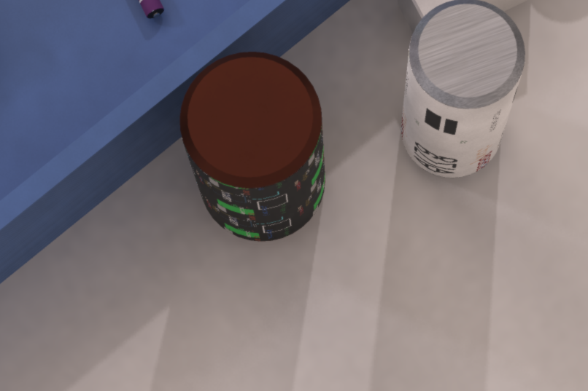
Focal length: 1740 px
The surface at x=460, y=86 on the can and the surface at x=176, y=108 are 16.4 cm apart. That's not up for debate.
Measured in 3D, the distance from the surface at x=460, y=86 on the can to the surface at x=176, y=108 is 16.4 cm.
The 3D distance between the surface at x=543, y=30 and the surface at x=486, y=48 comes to 15.1 cm.
